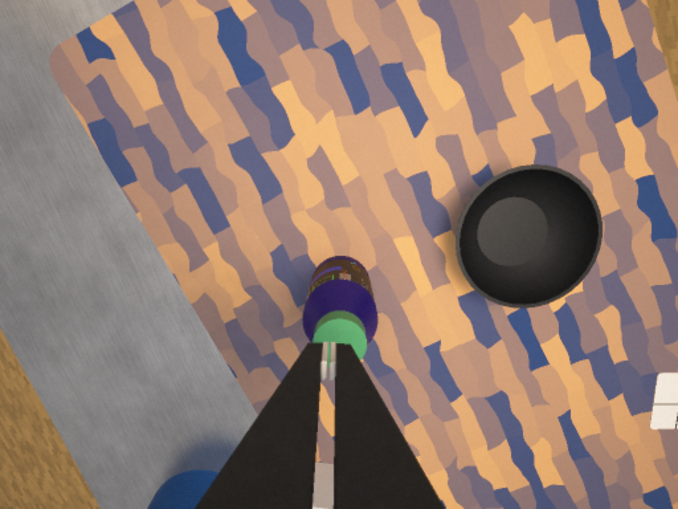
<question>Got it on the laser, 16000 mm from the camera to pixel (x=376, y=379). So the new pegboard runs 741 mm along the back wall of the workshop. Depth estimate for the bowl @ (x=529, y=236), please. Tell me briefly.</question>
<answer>It's about 330 mm away.</answer>
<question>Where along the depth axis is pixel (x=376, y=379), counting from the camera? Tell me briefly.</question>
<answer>About 363 mm, going by the photo. Is 16000 mm a typo?</answer>
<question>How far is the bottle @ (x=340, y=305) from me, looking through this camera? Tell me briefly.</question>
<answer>About 246 mm from the camera.</answer>
